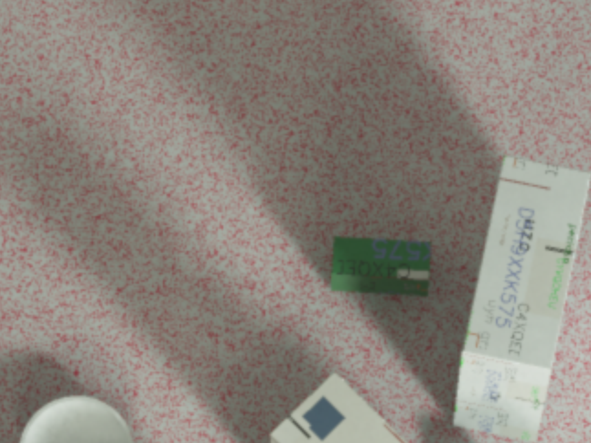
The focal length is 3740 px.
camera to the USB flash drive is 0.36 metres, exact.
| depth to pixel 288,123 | 2.82 metres |
